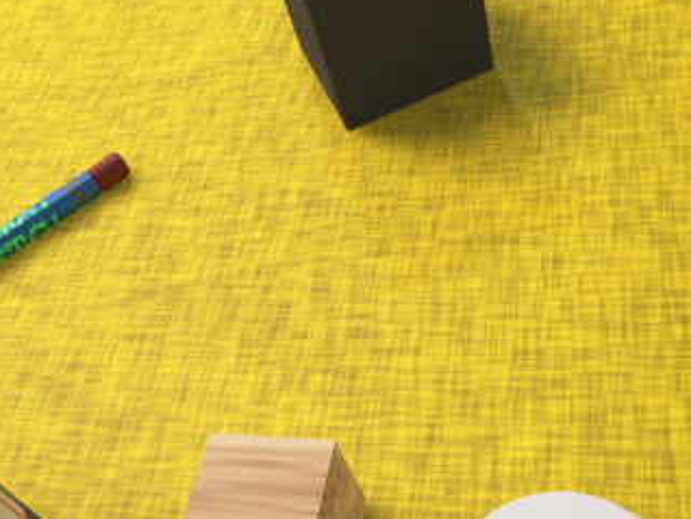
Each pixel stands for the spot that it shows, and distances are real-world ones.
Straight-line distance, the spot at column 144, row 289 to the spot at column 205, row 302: 2 cm.
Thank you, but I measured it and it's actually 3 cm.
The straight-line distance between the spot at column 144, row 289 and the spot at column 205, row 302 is 3 cm.
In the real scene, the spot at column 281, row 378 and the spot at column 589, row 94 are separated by 18 cm, point to point.
